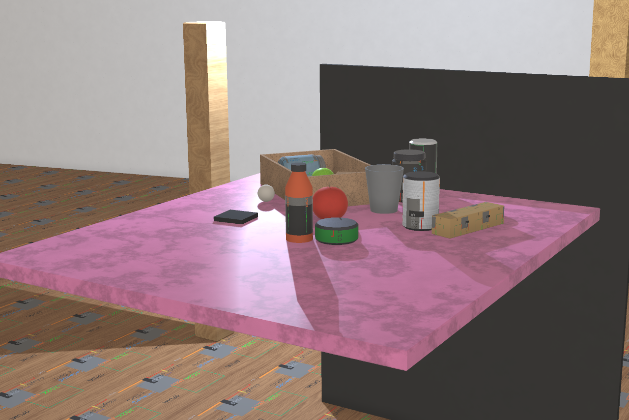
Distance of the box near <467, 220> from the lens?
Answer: 1.89m
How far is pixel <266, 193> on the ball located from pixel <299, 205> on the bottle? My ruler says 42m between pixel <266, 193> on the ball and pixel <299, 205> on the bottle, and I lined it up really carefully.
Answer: It looks closer to 0.34m, so I'd double-check that 42m.
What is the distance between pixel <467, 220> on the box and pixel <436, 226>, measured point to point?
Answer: 0.06m
